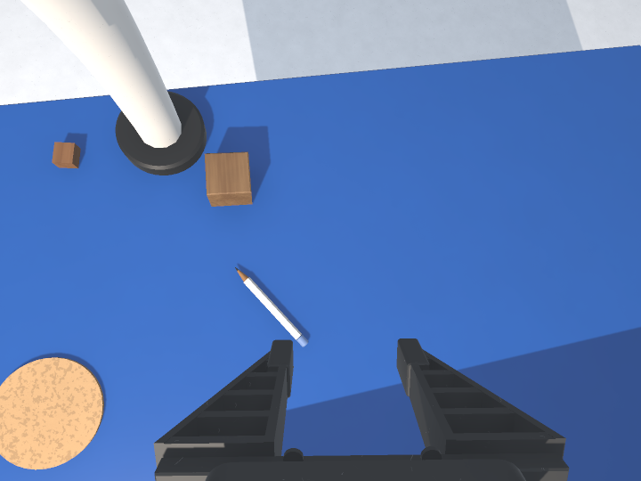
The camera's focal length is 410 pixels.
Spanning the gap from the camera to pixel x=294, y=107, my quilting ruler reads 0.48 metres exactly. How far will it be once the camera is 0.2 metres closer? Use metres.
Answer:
That comes to 0.28 metres.
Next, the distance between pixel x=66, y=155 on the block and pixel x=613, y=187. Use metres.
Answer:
It comes to 0.639 metres.
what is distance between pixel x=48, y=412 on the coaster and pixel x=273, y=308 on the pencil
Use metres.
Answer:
Straight line: 0.227 metres.
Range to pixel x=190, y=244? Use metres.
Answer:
That's 0.433 metres.
